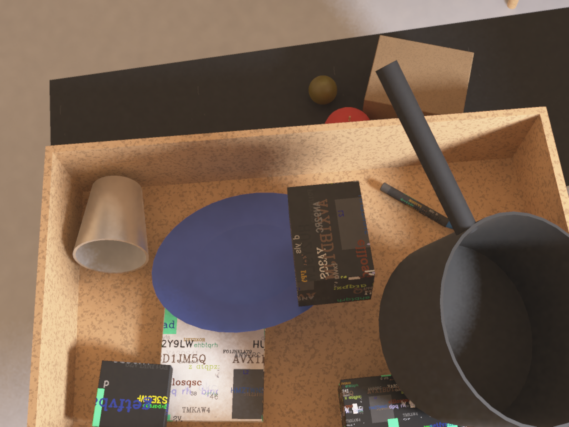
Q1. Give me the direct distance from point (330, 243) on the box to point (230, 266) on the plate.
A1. ~6.4 inches

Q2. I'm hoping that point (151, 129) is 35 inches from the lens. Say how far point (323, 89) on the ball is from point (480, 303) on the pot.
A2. It's about 14.3 inches.

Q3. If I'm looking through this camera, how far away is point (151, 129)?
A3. It's about 37.4 inches away.

